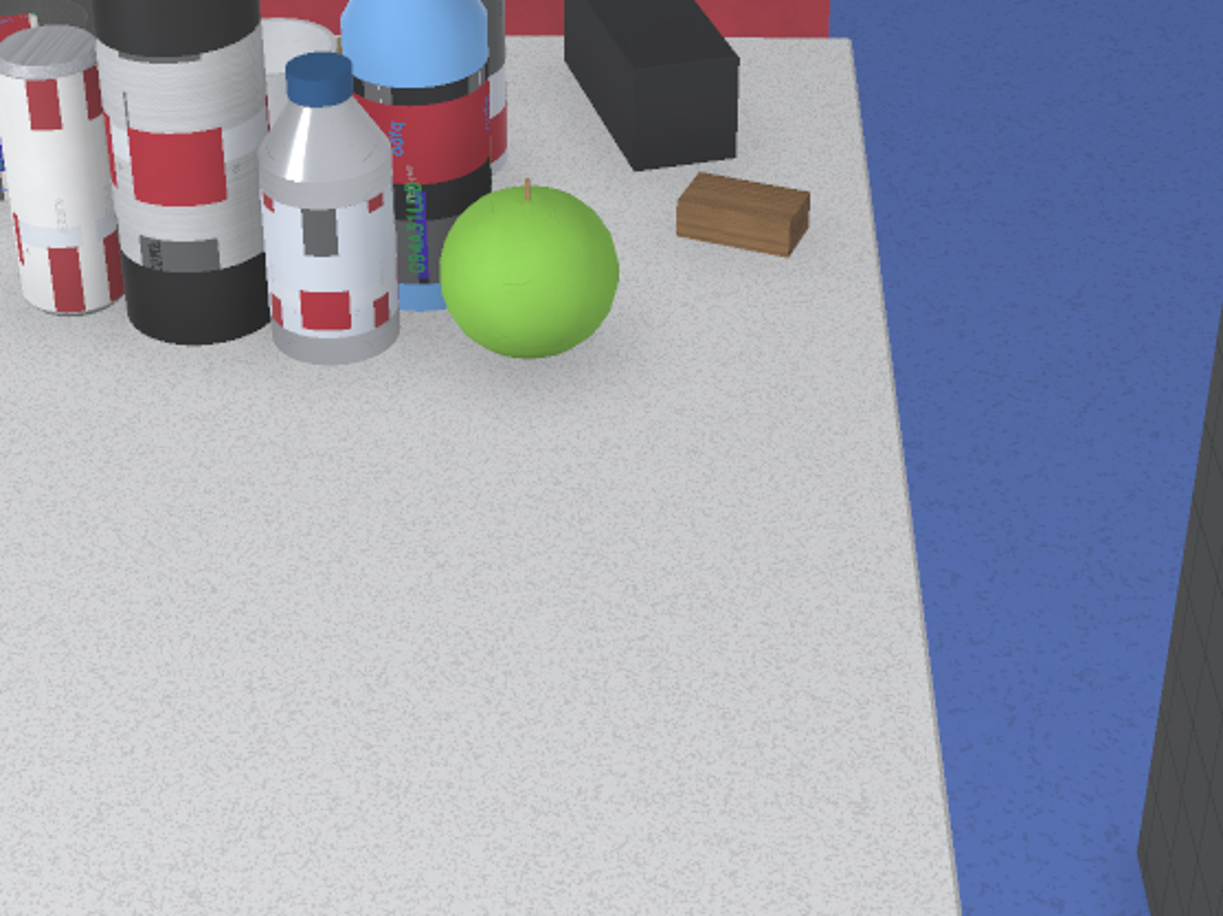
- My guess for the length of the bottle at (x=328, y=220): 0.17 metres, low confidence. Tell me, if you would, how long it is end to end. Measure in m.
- approx. 0.15 metres
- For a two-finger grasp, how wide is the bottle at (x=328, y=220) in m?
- approx. 0.06 metres
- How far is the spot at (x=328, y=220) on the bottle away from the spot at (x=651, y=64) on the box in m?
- approx. 0.24 metres
